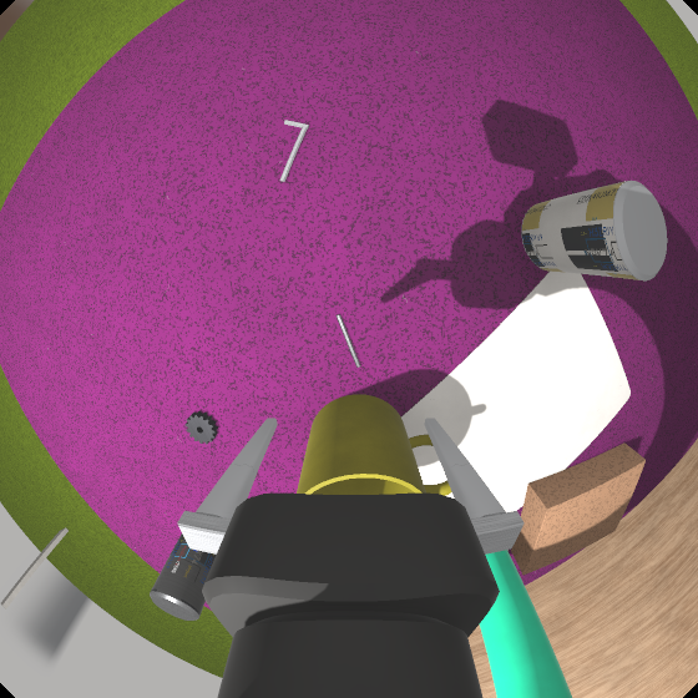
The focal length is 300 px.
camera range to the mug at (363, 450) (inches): 7.2
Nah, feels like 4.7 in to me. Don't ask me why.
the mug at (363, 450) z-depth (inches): 7.2
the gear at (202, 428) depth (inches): 10.6
